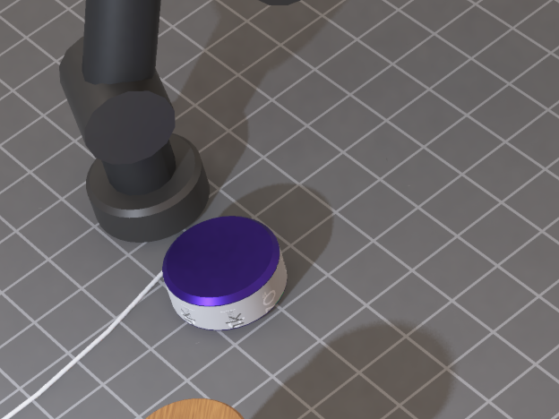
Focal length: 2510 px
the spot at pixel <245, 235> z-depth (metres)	1.78
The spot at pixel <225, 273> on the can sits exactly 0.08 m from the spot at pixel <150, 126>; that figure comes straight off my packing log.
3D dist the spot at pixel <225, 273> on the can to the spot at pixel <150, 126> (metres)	0.08
